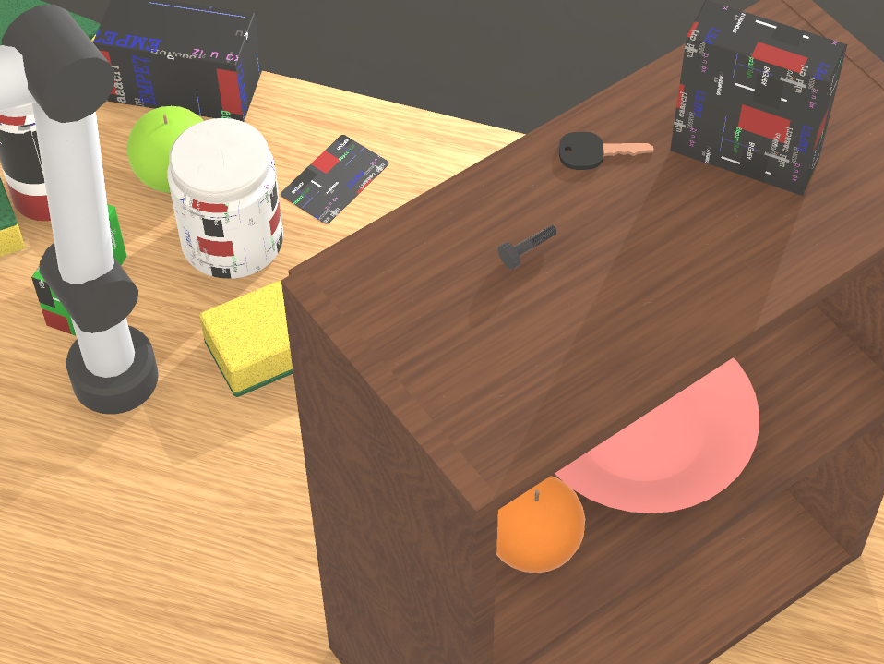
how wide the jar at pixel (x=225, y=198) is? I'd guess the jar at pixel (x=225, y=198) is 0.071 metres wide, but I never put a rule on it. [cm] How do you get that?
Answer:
Depth ≈ 151.5 cm
Endpoints: (173, 208), (277, 188)
Span in pixels = sqrt((277 - 173)^2 + (208 - 188)^2) = 106 px
Focal length ≈ 1900 px
Actual span = depth * span in pixels / focal length = 151.5 * 106 / 1900 = 8.5 cm
